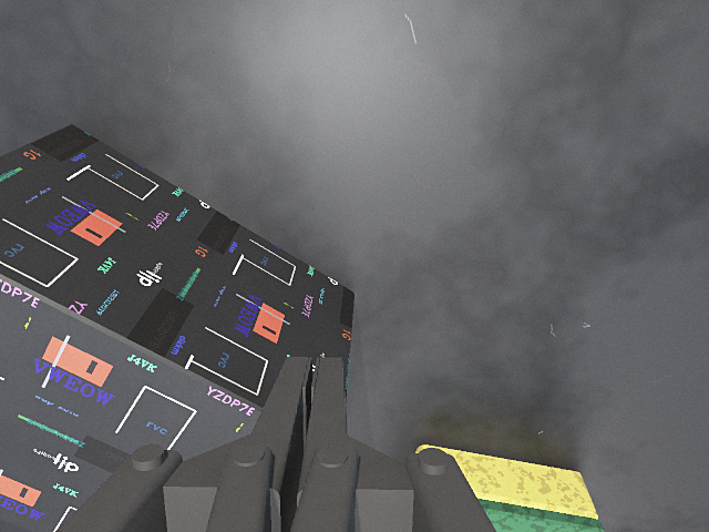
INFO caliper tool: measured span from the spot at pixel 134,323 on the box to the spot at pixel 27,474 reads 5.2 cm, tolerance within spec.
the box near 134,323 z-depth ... 11.1 cm.
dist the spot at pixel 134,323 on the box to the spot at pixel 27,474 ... 5.2 cm.
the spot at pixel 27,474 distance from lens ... 12.6 cm.
